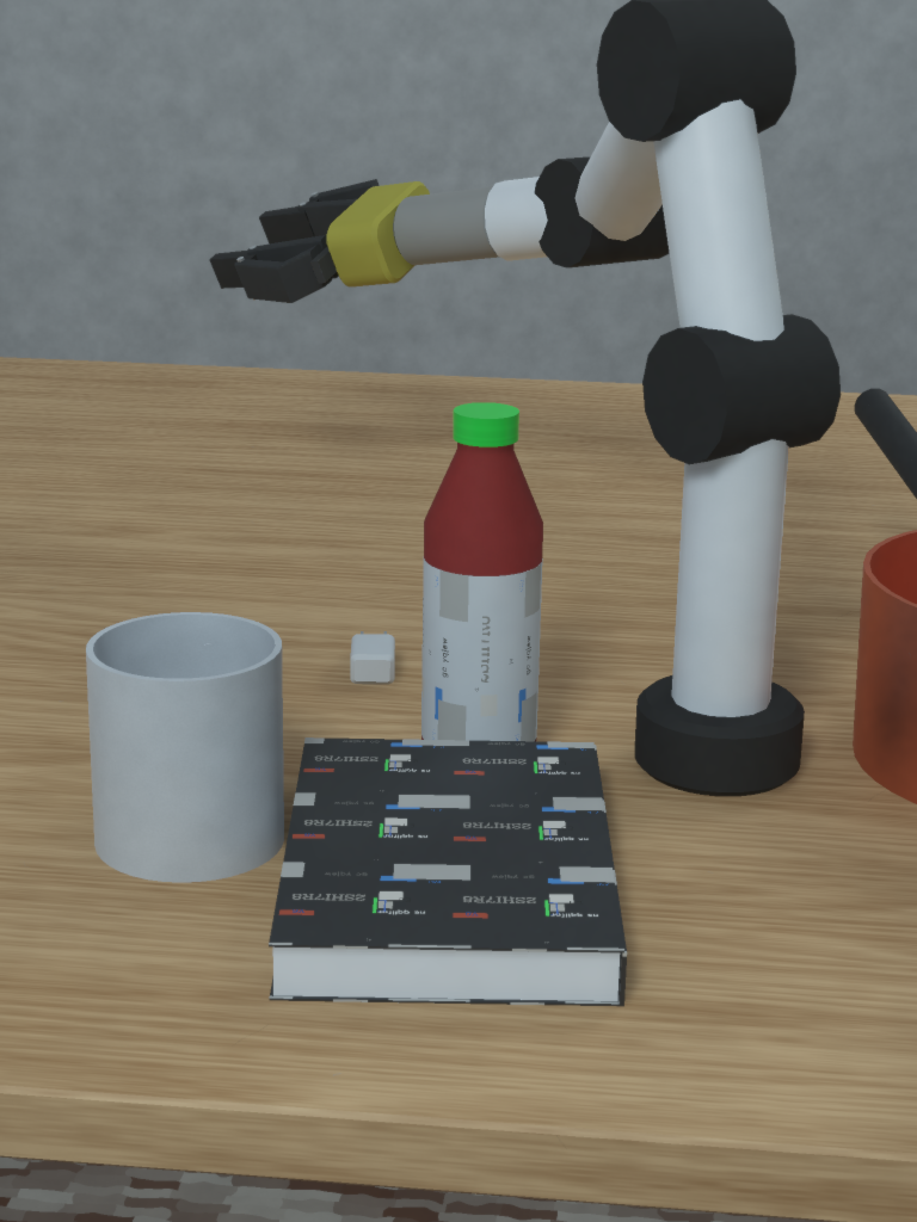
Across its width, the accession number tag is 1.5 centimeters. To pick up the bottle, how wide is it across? The physical width of the bottle comes out to 5.4 centimeters.
